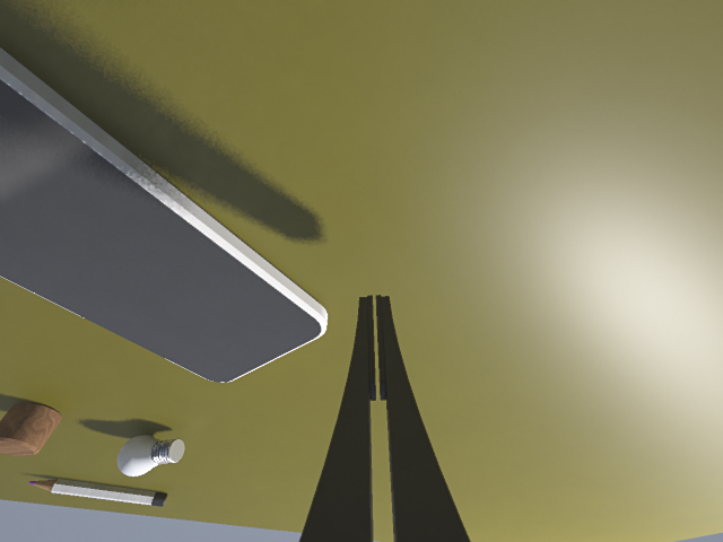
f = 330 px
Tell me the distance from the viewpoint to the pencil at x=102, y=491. 291 millimetres
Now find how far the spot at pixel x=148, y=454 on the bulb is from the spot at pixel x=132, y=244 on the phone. 171 millimetres
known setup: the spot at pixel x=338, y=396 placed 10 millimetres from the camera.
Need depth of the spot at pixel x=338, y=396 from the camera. That 10 millimetres doesn't fit this picture. I'd estimate 189 millimetres.
